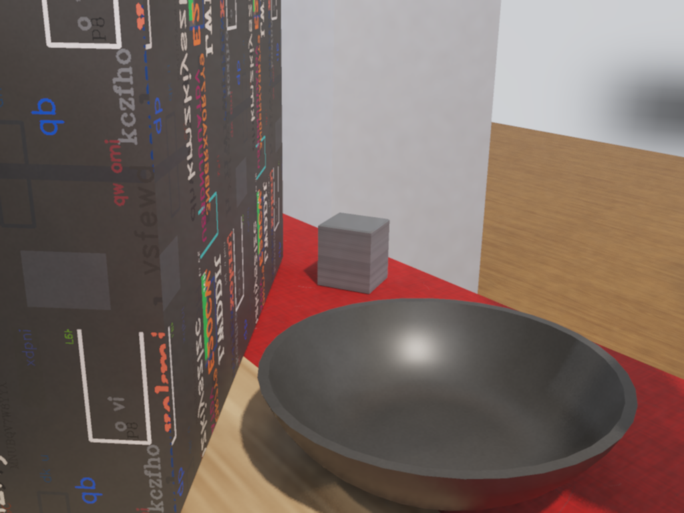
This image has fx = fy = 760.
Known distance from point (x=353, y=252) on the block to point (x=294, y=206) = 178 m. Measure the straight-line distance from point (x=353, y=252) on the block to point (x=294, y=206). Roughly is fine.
It looks closer to 178 cm, so I'd double-check that 178 m.
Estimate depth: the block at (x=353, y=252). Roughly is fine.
Close to 33 cm.
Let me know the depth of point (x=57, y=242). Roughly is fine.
Depth: 16 cm.
